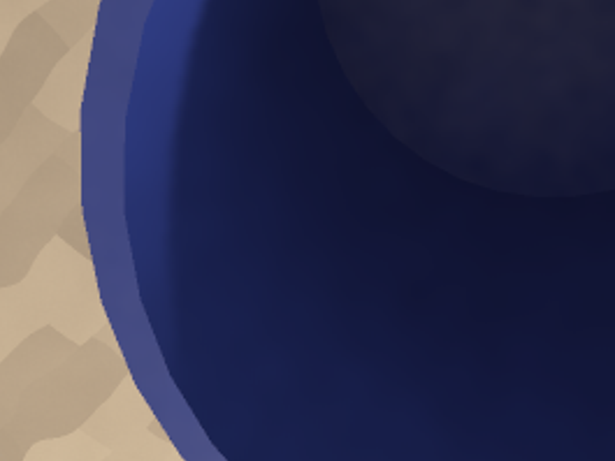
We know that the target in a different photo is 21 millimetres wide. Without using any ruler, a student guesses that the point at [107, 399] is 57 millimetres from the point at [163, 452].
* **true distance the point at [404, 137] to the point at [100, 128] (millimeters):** 112
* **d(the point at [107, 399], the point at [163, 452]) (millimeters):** 17
